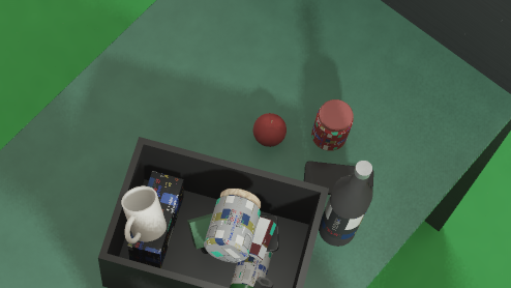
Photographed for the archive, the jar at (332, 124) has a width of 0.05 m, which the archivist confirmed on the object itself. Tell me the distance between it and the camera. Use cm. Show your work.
Physical span ≈ 5.0 cm (as stated)
Opposite edges: (316, 119), (348, 130)
Apparent span = √((348 - 316)² + (130 - 119)²) = 34 px
Focal length ≈ 1040 px
Distance from the camera = focal length × physical span / apparent span = 1040 × 5.0 / 34 = 152.9 cm
